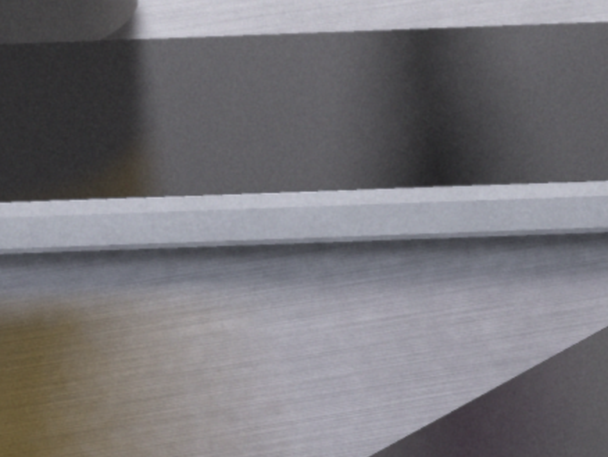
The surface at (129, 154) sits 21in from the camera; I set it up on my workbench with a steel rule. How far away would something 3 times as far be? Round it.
That comes to 63in.
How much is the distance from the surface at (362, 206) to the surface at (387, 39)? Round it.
Straight line: 2in.
